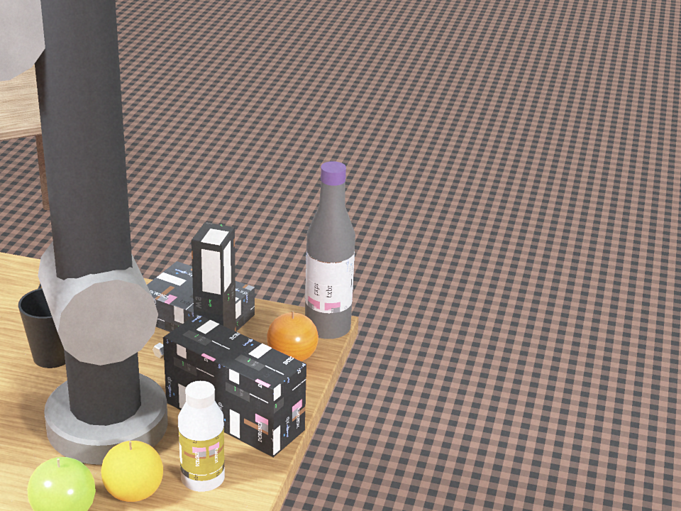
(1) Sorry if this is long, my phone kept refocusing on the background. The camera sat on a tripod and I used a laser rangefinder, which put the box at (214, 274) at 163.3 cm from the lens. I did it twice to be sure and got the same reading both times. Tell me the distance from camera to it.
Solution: 163.3 cm
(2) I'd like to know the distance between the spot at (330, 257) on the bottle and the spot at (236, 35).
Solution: About 399 cm
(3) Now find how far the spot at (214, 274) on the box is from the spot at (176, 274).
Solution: About 22.7 cm
